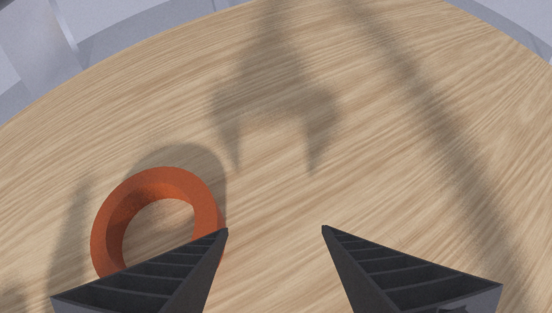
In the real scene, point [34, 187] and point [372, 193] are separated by 375mm, point to point.
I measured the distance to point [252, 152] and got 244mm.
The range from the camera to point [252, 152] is 244mm.
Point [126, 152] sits 262mm from the camera.
